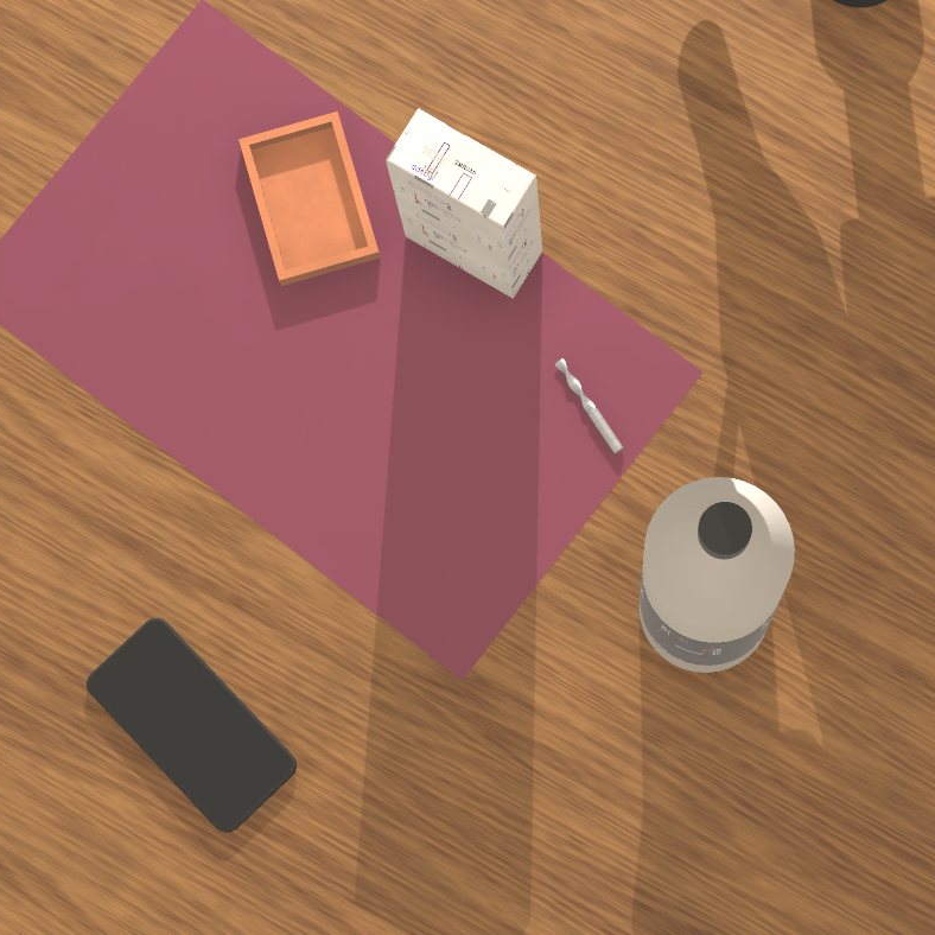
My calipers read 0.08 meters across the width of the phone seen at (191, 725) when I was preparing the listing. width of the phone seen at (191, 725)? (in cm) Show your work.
Physical size ≈ 8.0 cm (your figure)
There's nothing to calculate: the width is 8.0 cm.
